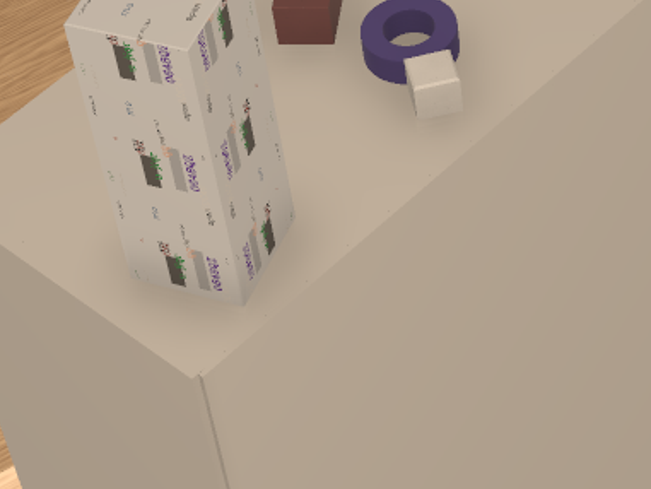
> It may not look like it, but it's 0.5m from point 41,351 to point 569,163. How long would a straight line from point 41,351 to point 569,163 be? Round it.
0.5m
